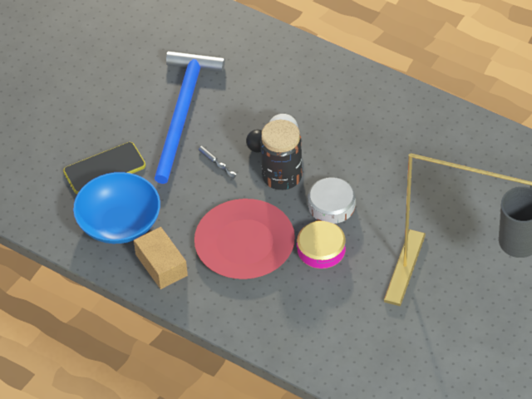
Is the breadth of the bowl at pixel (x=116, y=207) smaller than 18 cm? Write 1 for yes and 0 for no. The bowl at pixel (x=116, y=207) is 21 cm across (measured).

0

